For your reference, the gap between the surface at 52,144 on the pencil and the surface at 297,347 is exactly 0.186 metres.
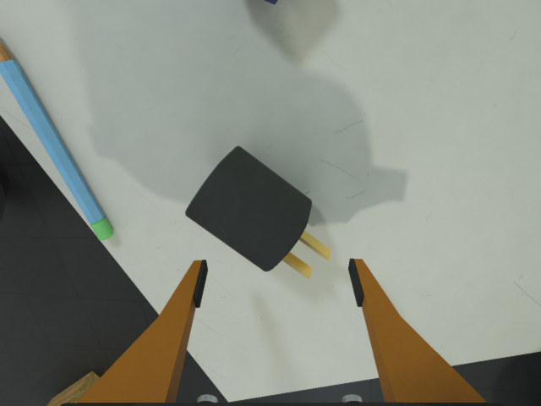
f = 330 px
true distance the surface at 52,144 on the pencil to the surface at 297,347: 0.186 metres.
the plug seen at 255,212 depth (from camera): 0.132 metres.
